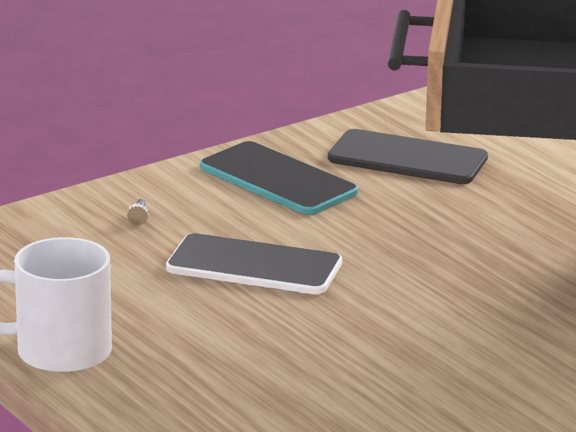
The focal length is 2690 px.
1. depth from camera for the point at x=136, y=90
Maybe 4.6 meters.
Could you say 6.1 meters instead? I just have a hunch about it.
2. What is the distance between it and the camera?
It's 4.6 meters away.
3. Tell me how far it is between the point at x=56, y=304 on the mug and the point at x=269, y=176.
It comes to 0.4 meters.
